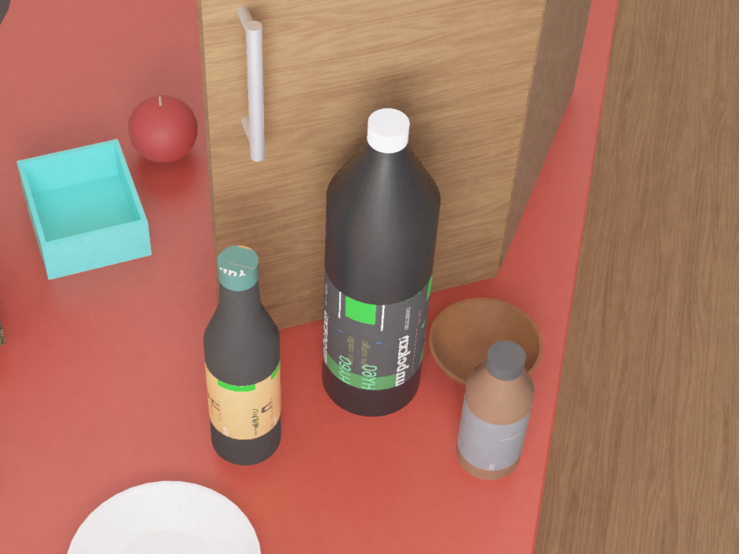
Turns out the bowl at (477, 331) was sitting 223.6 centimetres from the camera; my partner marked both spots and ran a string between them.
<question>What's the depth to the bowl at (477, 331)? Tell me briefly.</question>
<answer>It's 223.6 centimetres.</answer>
